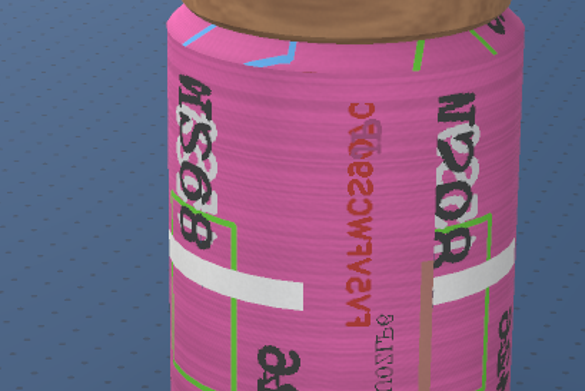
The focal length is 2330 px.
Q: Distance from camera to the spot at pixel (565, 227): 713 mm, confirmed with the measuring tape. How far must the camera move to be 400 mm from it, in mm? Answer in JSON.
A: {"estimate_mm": 313}
